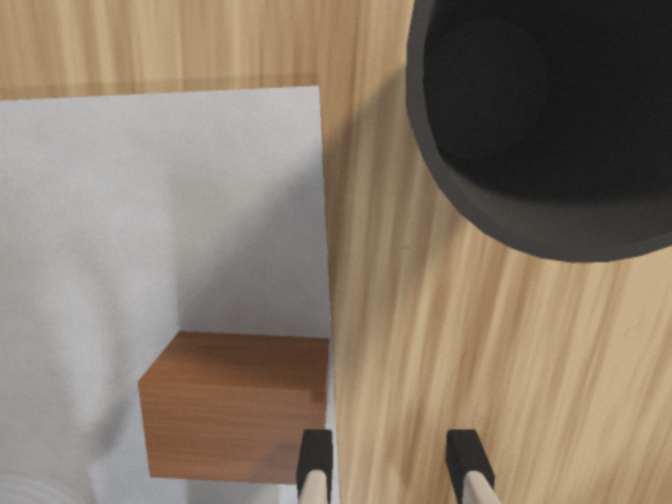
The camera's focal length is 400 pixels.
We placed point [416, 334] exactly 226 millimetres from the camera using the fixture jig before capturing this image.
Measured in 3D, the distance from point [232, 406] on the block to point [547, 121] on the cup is 192 millimetres.
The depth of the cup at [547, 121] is 177 millimetres.
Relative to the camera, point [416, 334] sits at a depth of 226 millimetres.
